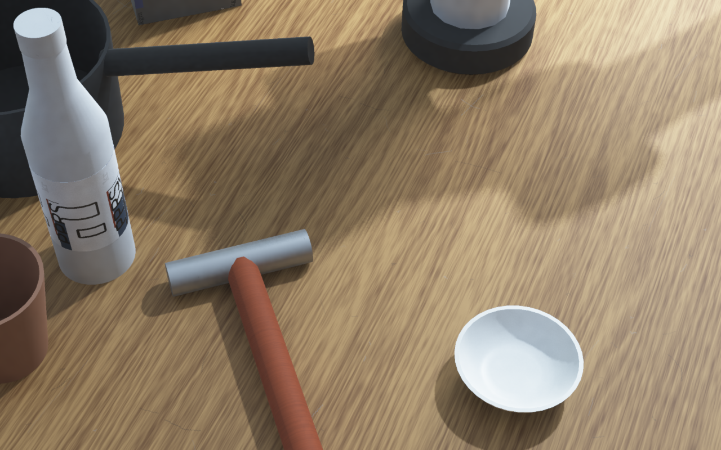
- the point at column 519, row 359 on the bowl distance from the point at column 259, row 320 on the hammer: 19cm
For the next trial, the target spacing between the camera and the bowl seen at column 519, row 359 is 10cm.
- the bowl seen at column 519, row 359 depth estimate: 83cm
